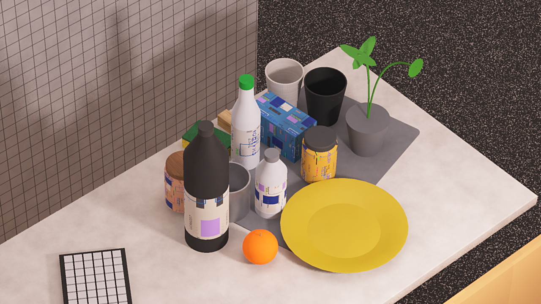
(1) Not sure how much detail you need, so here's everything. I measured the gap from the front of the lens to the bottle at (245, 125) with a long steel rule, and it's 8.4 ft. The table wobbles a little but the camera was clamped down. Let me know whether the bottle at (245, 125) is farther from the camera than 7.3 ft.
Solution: Yes.
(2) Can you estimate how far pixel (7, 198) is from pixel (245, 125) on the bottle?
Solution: 1.6 ft.
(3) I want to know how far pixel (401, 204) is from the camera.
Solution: 8.5 ft.
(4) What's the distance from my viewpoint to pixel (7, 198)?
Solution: 9.2 ft.
